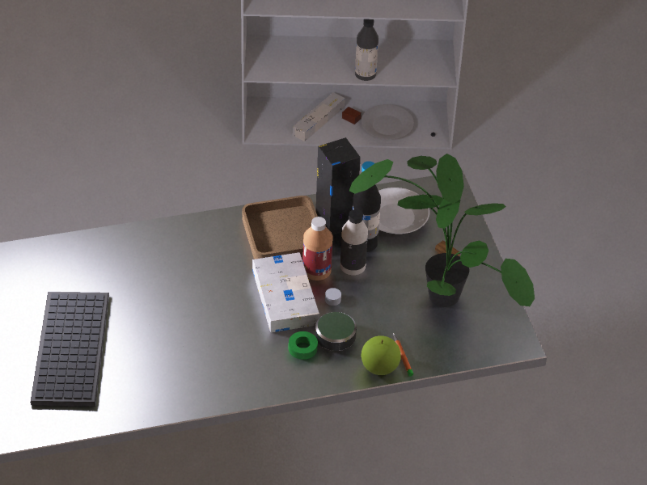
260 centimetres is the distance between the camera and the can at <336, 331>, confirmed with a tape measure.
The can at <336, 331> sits 260 centimetres from the camera.
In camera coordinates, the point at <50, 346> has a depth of 258 centimetres.
